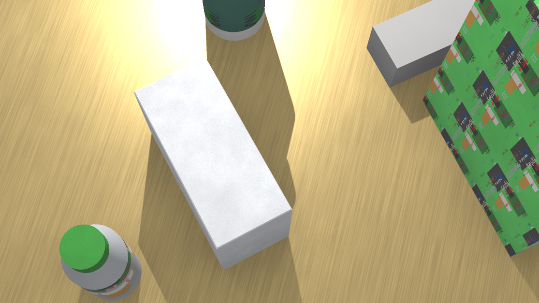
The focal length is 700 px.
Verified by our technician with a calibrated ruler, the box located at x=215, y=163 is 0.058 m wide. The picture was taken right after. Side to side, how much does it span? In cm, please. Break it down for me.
True size ≈ 5.8 cm (your figure)
Answer: 5.8 cm
